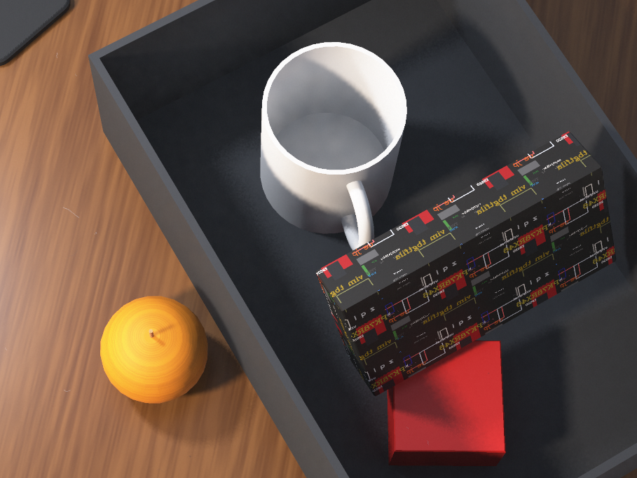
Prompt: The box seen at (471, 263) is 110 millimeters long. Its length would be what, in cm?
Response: It's 11 cm long.

